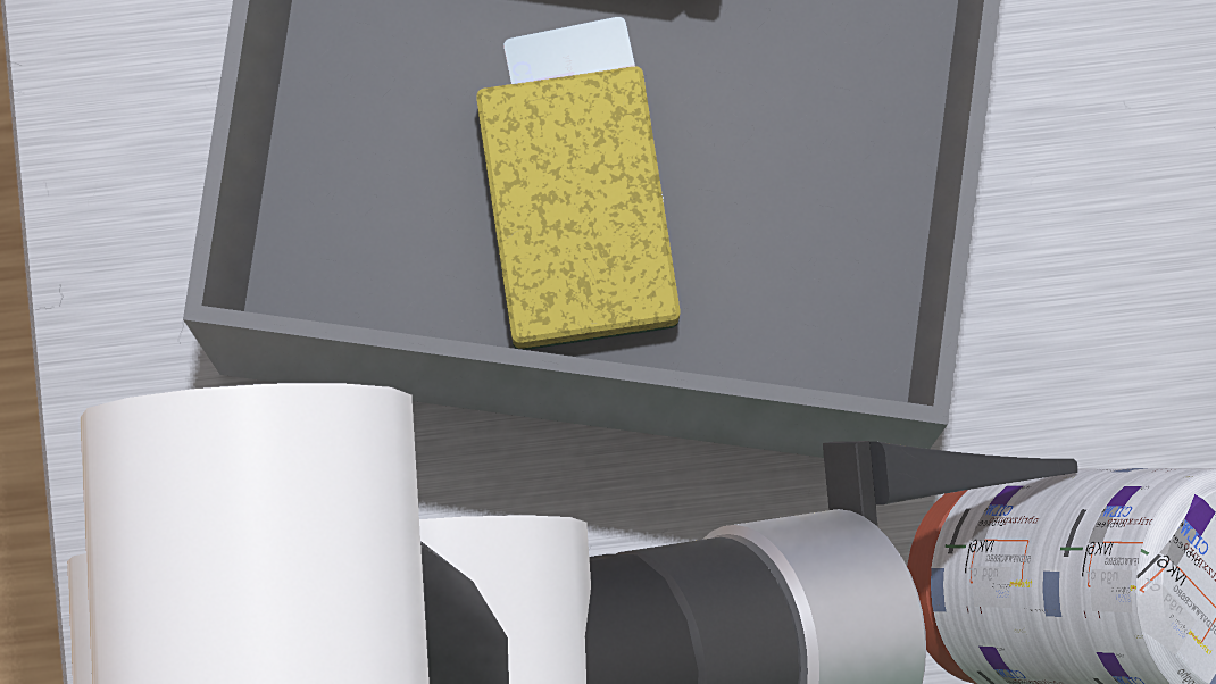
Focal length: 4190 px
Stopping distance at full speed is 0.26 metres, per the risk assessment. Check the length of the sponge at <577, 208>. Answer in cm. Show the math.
Distance ≈ 178.1 cm
Opposite edges: (559, 78), (598, 338)
Size in the image = √((598 - 559)² + (338 - 78)²) = 263 px
Actual size = distance · size in the image / focal length = 178.1 · 263 / 4190 = 11.2 cm
